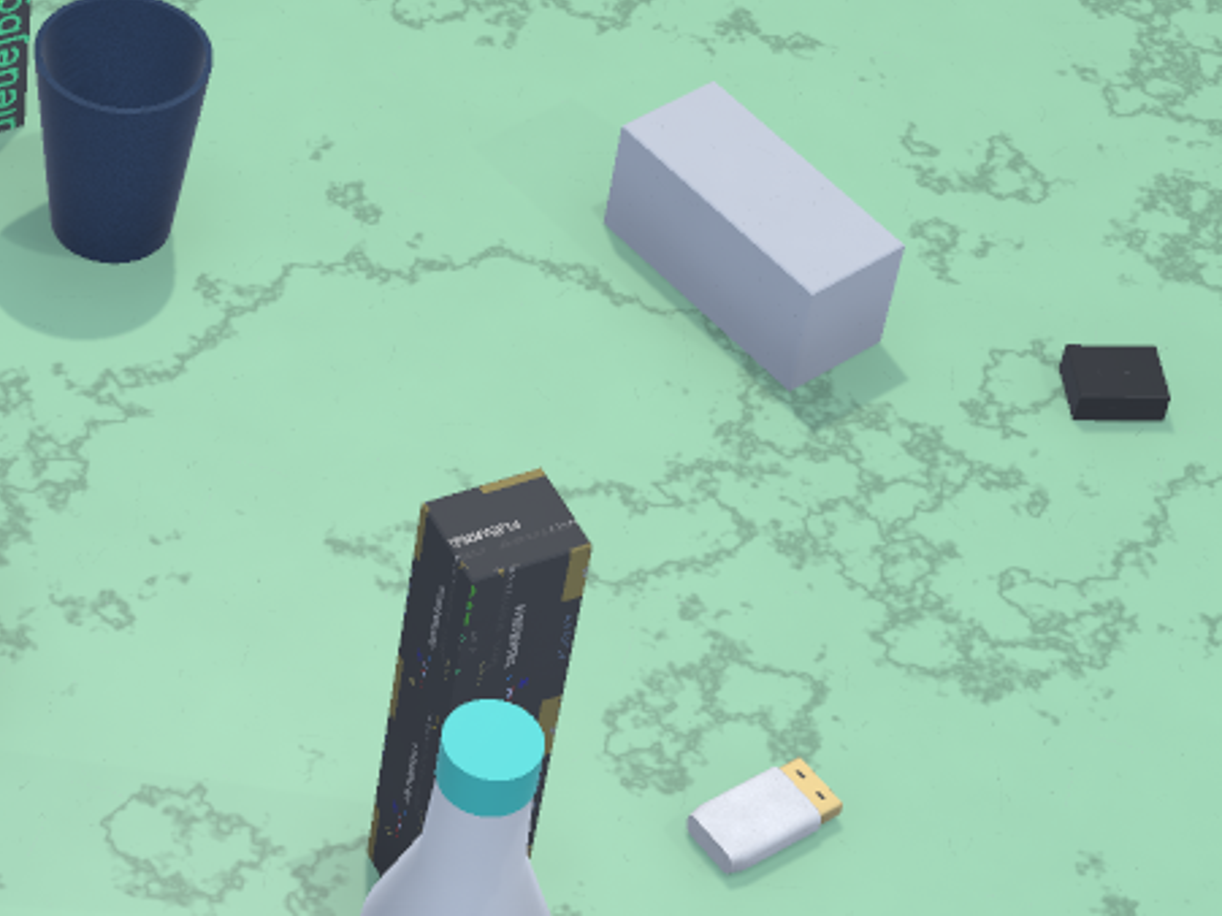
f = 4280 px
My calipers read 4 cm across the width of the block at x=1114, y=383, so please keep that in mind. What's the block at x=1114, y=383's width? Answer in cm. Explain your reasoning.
True size ~ 4.0 cm (your figure)
So the width is 4.0 cm.
